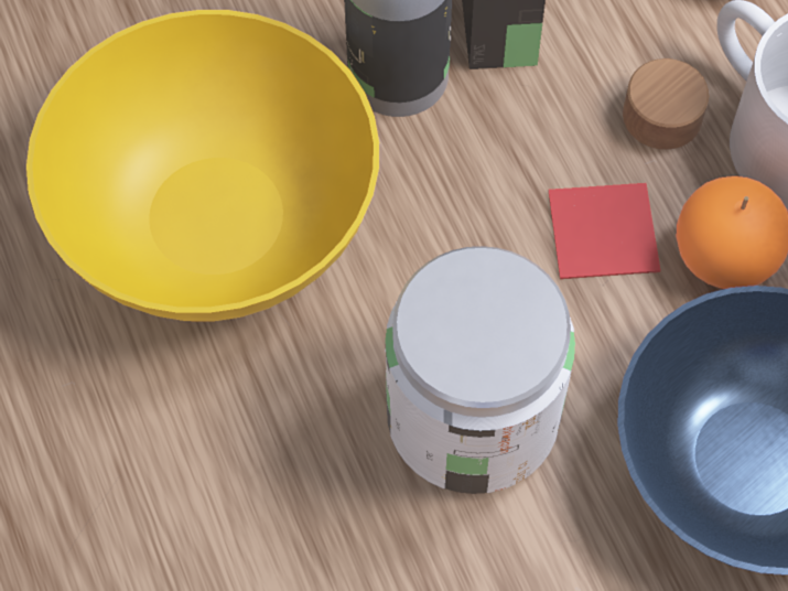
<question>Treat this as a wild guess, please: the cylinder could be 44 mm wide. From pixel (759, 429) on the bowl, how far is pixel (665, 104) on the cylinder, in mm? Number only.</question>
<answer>188</answer>
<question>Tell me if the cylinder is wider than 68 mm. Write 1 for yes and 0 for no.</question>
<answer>0</answer>
